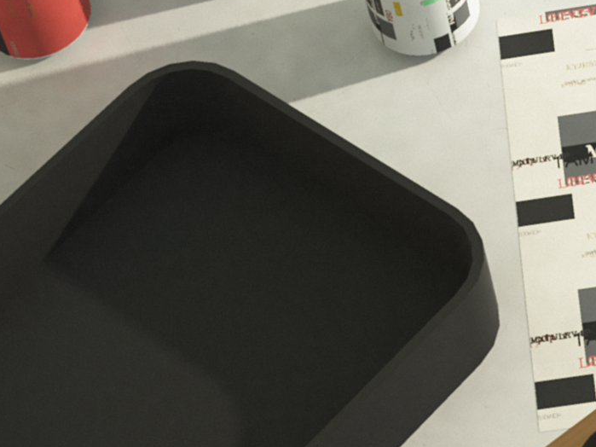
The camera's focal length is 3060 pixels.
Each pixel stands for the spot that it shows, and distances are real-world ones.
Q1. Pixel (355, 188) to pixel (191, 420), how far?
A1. 0.16 meters

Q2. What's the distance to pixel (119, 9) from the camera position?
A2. 1.89 meters

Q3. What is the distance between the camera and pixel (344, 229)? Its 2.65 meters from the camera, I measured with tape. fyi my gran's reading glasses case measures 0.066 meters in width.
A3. 2.65 meters

